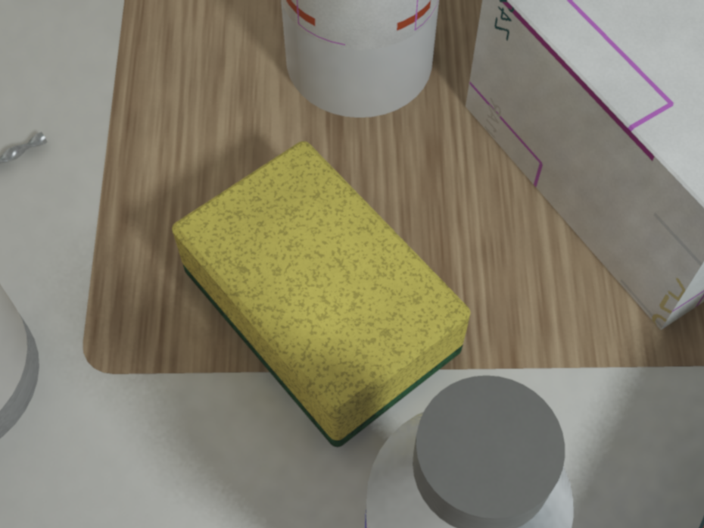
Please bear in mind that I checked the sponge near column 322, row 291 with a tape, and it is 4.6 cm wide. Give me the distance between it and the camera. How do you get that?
Physical span = 4.6 cm, as given
Endpoints: (248, 346), (390, 226)
Span in the image = sqrt((390 - 248)**2 + (346 - 226)**2) = 186 px
Focal length ~ 1010 px
Distance from the camera = focal length * physical span / span in the image = 1010 * 4.6 / 186 = 25.0 cm
